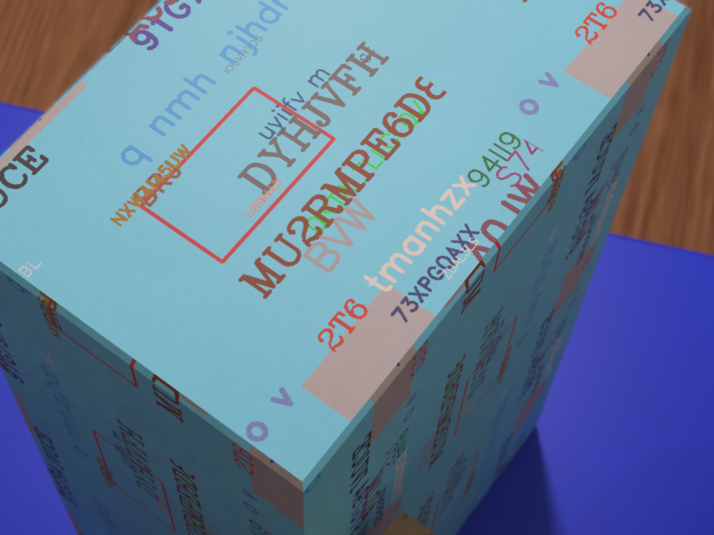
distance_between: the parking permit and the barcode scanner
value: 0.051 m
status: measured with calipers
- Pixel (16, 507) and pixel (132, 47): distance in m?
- Around 0.174 m.
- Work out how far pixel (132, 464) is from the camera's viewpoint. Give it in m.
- Around 0.229 m.
